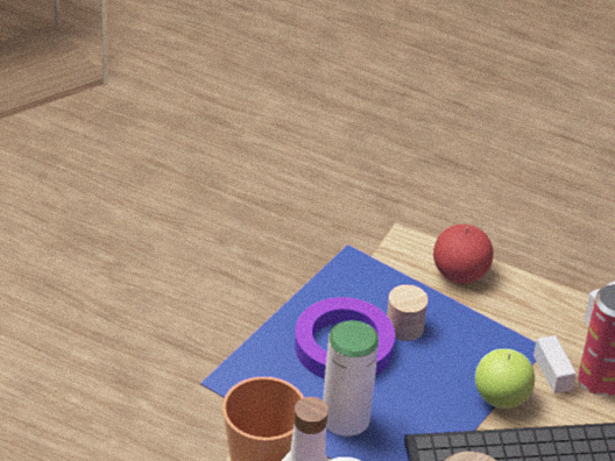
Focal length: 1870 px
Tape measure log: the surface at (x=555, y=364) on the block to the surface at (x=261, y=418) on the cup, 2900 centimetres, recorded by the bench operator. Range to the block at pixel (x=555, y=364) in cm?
Depth: 210 centimetres.
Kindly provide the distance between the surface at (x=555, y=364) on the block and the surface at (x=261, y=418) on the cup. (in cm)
Roughly 35 centimetres. The 2900 centimetres figure must have the wrong number or unit.
